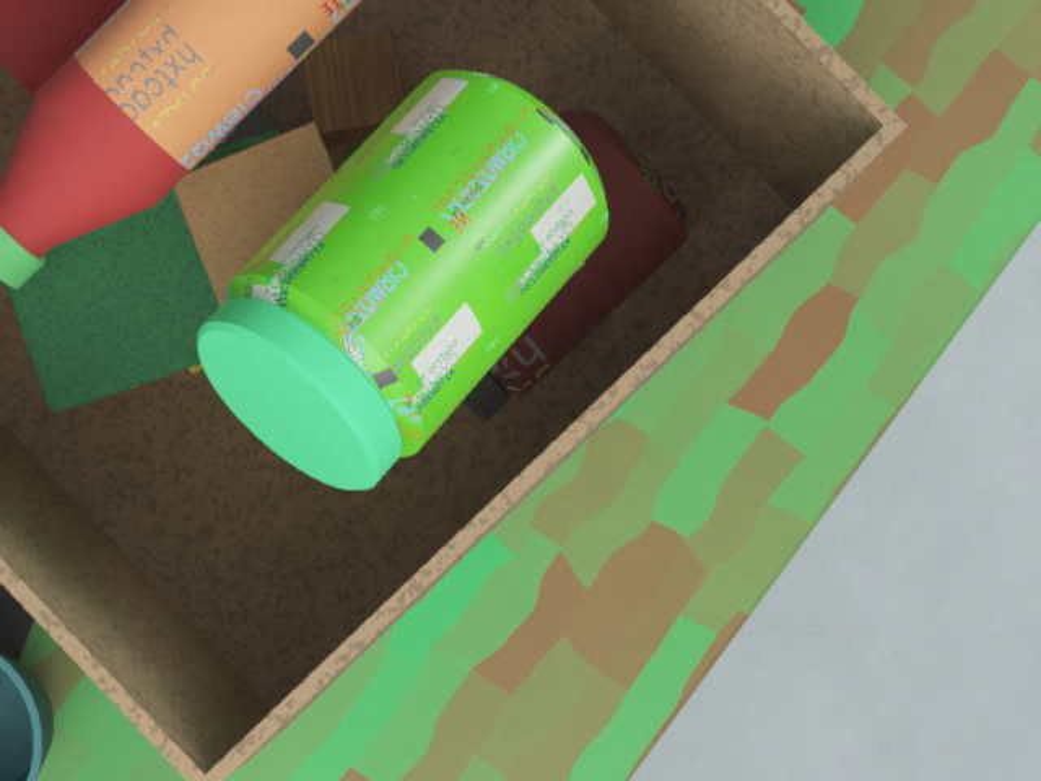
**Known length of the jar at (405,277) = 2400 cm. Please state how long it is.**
2400 cm can't be right. It looks like about 14 cm.

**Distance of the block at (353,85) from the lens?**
90.2 cm

